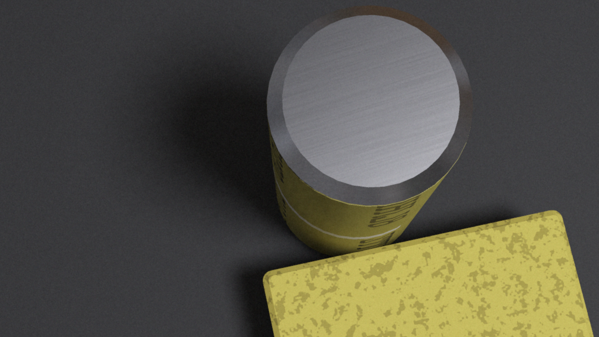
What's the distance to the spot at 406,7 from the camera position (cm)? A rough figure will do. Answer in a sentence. The camera sees the spot at 406,7 at a depth of 41 cm.
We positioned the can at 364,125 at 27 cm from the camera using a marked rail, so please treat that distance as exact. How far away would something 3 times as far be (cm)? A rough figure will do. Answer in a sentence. Going by the figure you gave, it's 81 cm.
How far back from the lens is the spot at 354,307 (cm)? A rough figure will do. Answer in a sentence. The spot at 354,307 is at a depth of 36 cm.
